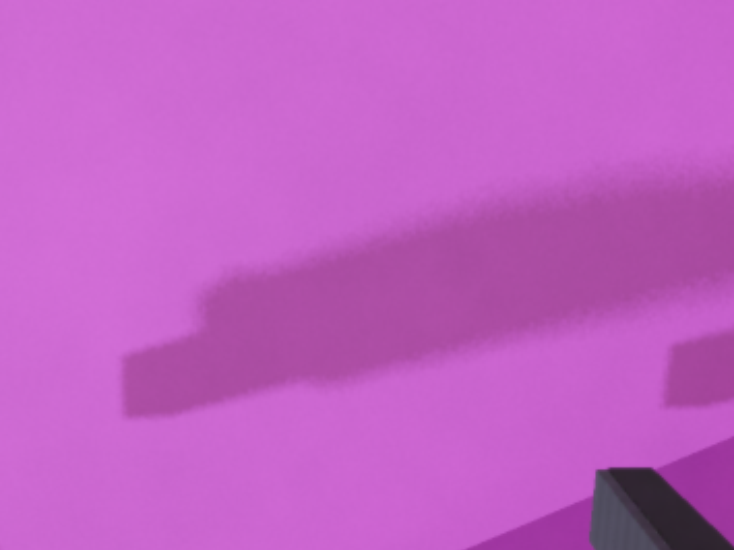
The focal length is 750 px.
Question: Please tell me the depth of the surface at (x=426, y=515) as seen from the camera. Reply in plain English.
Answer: The surface at (x=426, y=515) has a depth from the camera of 12.7cm.

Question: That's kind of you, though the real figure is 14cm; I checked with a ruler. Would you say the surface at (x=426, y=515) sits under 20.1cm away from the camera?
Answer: Yes.

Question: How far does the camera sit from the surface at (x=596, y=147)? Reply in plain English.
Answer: Relative to the camera, the surface at (x=596, y=147) sits at a depth of 12.8cm.

